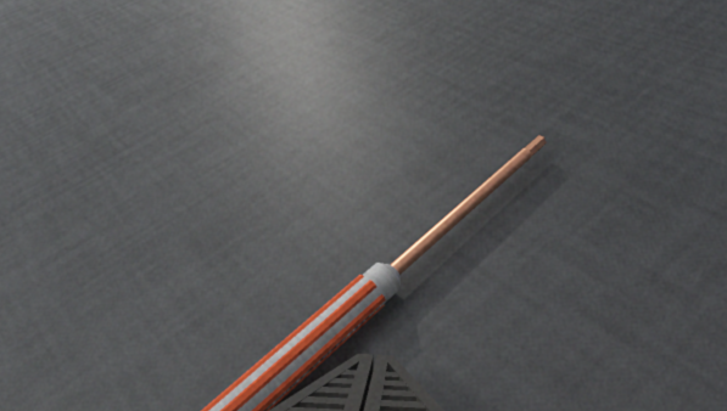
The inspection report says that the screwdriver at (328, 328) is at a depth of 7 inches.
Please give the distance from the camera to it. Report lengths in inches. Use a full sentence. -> The depth of the screwdriver at (328, 328) is 7 inches.
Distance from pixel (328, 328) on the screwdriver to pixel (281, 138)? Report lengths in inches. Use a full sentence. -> In the real scene, pixel (328, 328) on the screwdriver and pixel (281, 138) are separated by 4.9 inches, point to point.
